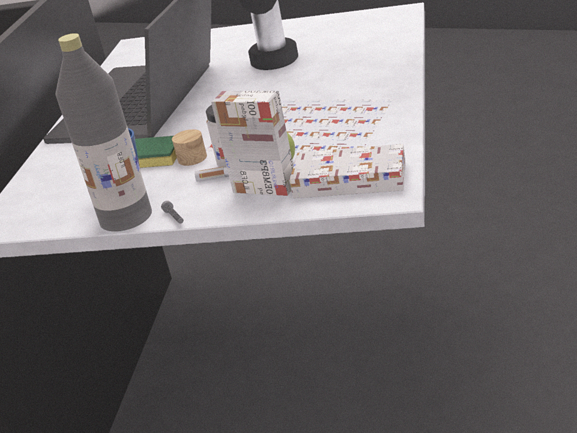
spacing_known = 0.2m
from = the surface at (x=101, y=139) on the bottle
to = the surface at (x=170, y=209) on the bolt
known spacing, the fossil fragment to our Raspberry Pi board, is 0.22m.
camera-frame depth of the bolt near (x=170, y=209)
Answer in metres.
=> 1.7m
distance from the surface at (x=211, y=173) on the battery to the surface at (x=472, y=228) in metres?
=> 1.57m
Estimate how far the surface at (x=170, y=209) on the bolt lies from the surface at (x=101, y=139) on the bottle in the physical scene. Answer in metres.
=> 0.2m
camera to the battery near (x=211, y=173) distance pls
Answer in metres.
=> 1.8m
